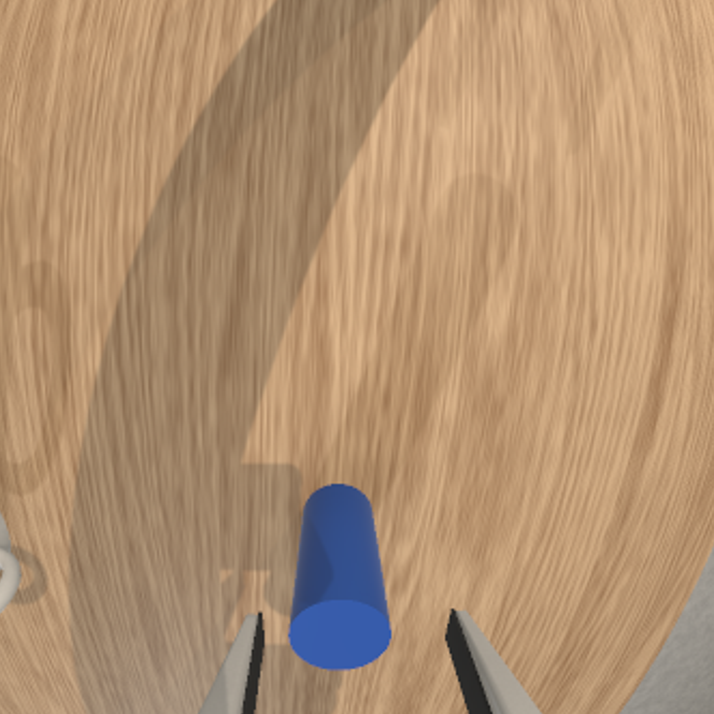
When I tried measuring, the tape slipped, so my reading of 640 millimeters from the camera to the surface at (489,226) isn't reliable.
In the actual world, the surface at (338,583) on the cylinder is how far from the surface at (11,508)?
Somewhere around 193 millimeters.
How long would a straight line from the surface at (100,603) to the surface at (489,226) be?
That's roughly 273 millimeters.
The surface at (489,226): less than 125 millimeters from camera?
no
